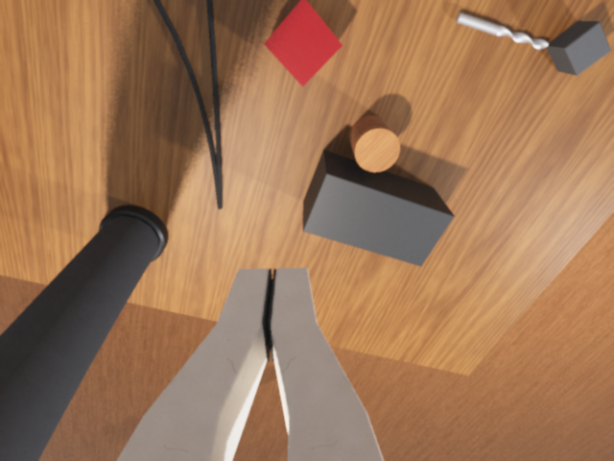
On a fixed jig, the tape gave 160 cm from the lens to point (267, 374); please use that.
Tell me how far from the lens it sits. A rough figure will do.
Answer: 160 cm
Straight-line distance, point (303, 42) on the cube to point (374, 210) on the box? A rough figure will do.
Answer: 14 cm
